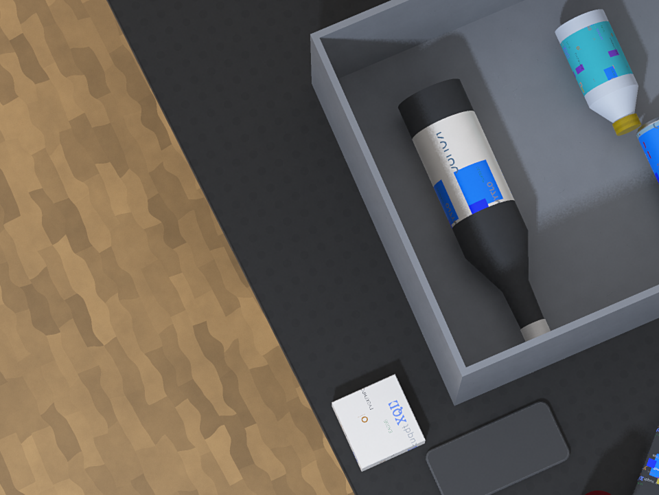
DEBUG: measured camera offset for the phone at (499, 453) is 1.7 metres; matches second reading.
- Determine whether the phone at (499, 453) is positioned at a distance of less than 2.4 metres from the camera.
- Yes
